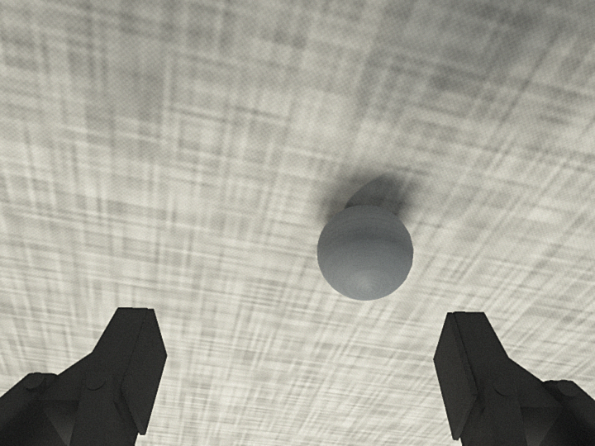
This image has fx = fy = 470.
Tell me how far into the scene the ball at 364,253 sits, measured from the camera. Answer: 176 mm
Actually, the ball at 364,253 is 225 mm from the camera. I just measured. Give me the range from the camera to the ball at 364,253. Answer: 225 mm
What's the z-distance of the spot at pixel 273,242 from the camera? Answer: 282 mm
